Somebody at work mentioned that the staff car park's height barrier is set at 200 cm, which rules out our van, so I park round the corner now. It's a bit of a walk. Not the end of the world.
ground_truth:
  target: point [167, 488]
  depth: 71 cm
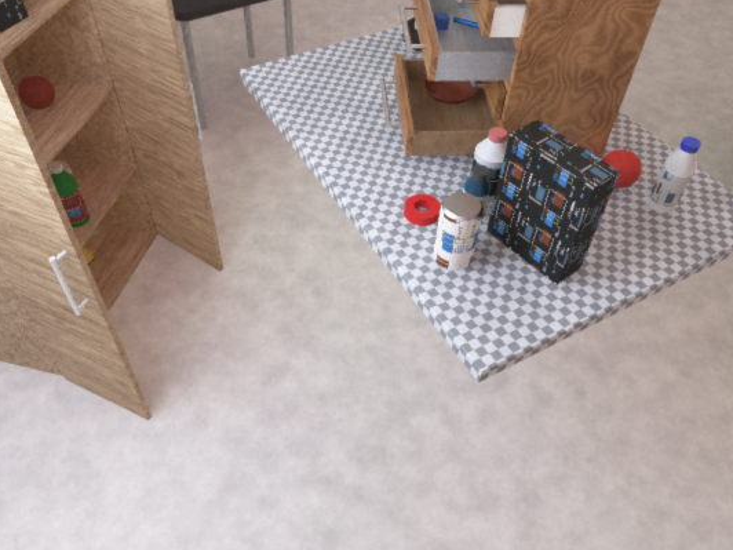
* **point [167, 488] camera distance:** 71 cm
